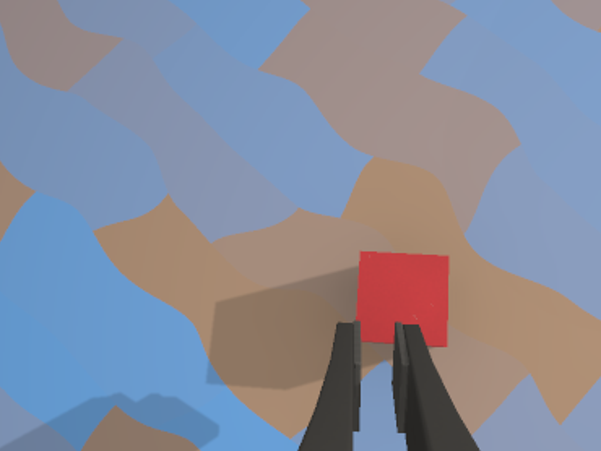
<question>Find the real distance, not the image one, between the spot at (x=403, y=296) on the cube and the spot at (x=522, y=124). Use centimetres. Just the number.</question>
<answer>7.3</answer>
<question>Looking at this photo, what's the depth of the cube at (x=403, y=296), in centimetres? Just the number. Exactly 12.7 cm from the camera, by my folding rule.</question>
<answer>12.7</answer>
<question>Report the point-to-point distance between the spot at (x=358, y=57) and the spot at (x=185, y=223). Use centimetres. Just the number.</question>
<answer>7.9</answer>
